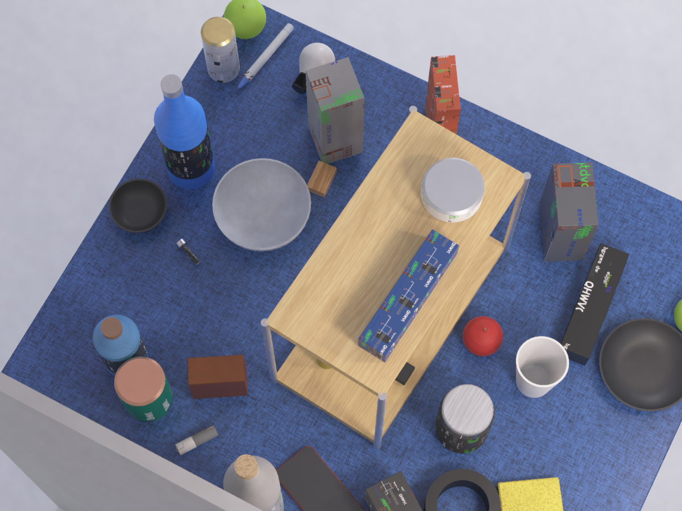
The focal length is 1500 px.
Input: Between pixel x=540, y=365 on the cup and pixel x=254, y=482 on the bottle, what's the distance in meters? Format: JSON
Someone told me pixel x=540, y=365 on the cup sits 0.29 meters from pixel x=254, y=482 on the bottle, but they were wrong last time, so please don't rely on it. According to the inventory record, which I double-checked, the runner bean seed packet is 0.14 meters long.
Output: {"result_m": 0.54}
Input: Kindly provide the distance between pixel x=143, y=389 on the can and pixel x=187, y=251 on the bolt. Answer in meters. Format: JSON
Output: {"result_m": 0.27}
